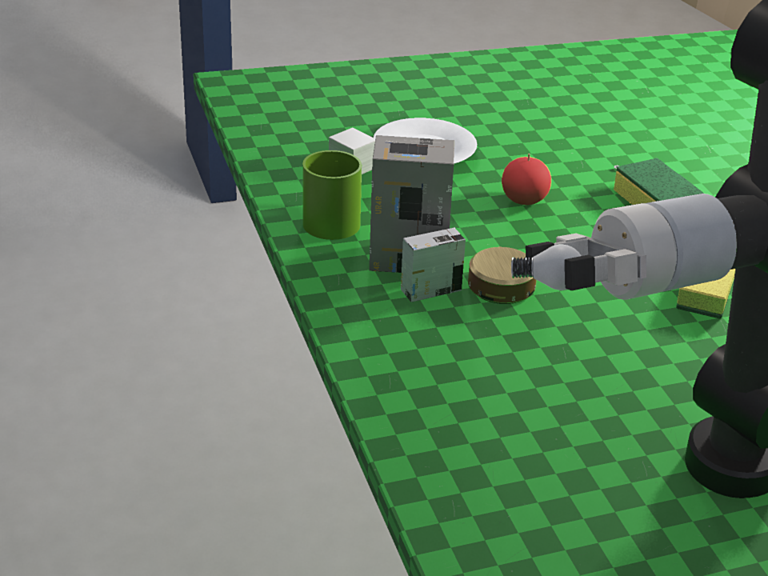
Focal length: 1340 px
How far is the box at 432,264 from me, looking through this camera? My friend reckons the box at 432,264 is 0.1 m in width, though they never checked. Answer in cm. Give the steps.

Actual size ~ 7.6 cm
Opposite edges: (402, 271), (463, 258)
Size in pixels = sqrt((463 - 402)**2 + (271 - 258)**2) = 62 px
Distance from the camera = focal length * actual size / size in pixels = 1340 * 7.6 / 62 = 164.3 cm
